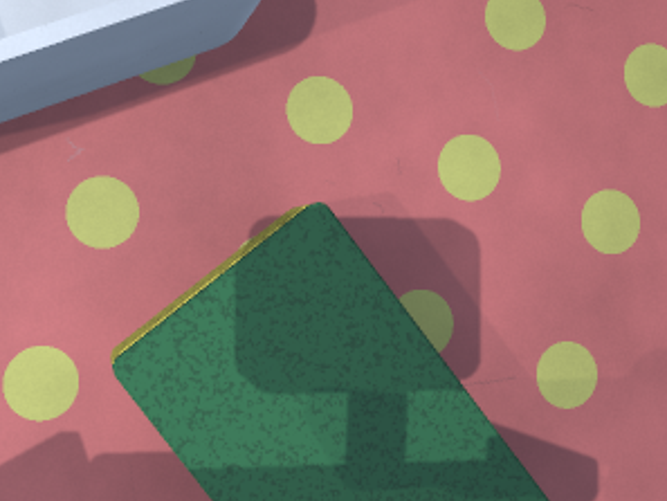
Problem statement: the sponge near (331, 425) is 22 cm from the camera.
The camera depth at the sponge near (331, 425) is 22 cm.
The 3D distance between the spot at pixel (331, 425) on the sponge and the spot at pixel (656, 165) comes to 14 cm.
